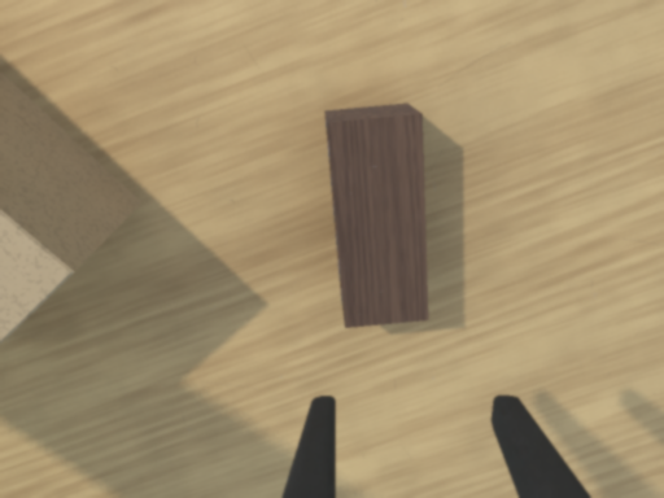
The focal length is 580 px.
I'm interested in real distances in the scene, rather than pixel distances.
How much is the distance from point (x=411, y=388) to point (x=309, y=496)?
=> Around 8.4 inches
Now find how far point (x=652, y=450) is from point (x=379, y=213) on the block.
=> Around 8.9 inches
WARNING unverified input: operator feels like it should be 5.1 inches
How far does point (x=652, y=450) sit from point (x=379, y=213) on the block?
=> Around 8.9 inches
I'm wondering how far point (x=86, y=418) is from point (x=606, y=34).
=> Around 12.2 inches
